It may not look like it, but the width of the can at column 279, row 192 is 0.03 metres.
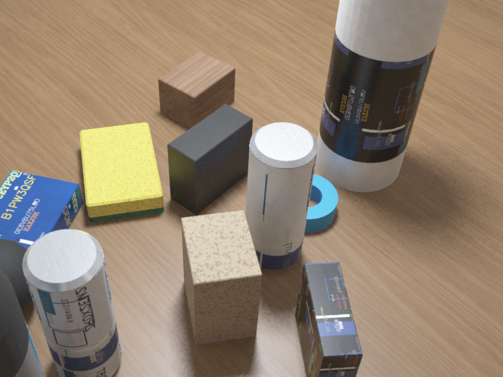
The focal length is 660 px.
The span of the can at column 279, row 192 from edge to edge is 0.03 metres.
